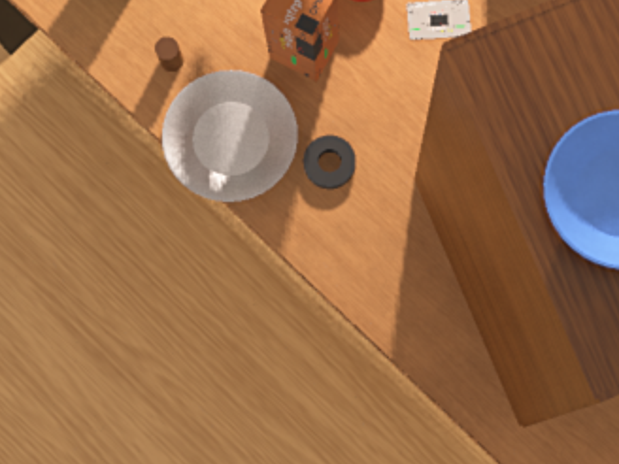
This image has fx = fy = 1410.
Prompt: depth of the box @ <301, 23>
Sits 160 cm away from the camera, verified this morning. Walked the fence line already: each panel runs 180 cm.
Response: 160 cm.

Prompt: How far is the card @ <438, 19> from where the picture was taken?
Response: 179 cm.

